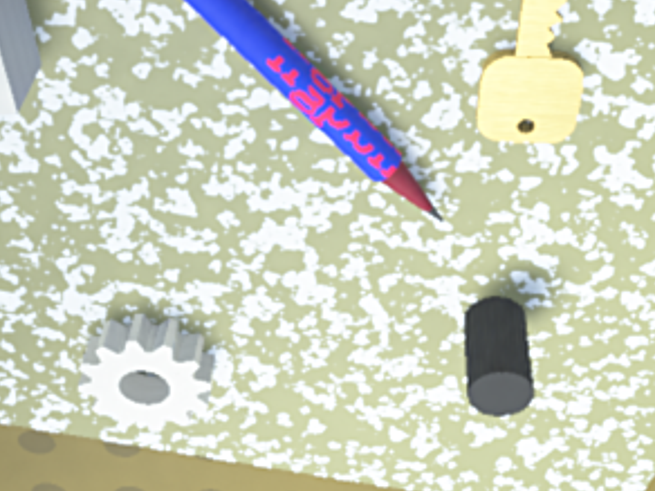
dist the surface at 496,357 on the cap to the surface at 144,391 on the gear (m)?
0.095 m.
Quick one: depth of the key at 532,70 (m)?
0.218 m.
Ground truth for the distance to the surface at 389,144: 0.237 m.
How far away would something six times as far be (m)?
1.422 m.
